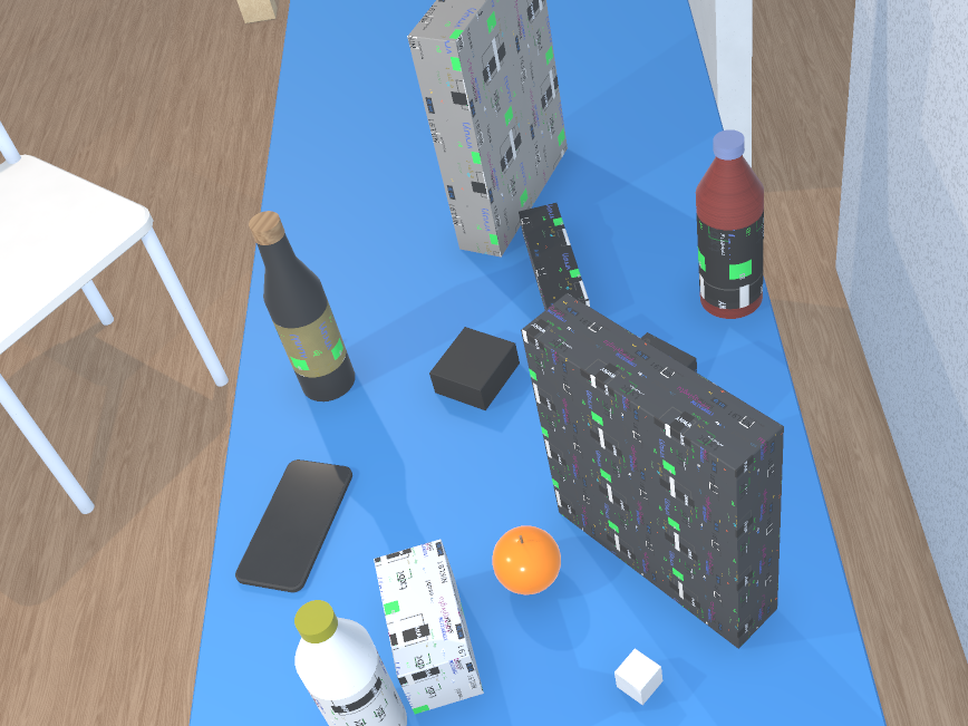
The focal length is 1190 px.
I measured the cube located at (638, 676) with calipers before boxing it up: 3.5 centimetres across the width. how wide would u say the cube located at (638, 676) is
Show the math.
True span ≈ 3.5 cm (your figure)
No estimate is needed, so the answer is 3.5 cm.
